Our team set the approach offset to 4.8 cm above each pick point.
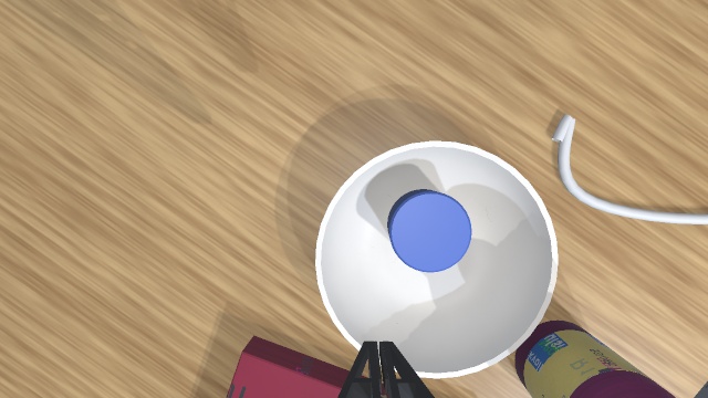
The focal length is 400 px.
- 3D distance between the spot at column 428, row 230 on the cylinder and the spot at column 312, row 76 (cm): 11.5
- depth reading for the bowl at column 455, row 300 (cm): 23.7
